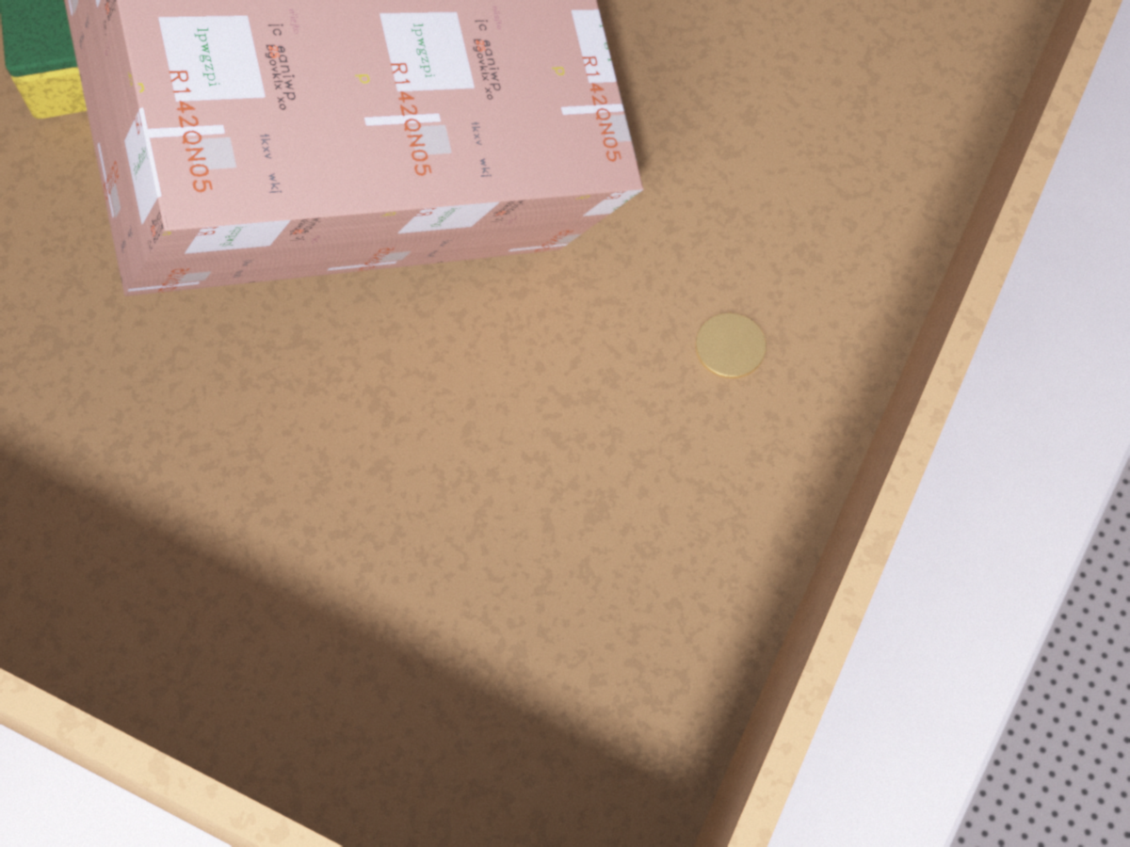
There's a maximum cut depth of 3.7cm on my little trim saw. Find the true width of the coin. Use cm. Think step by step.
Distance ≈ 50.8 cm
Opposite edges: (695, 345), (766, 345)
Span in the image = 766 − 695 = 71 px
Focal length ≈ 1460 px
Actual span = distance × span in the image ÷ focal length = 50.8 × 71 ÷ 1460 = 2.5 cm
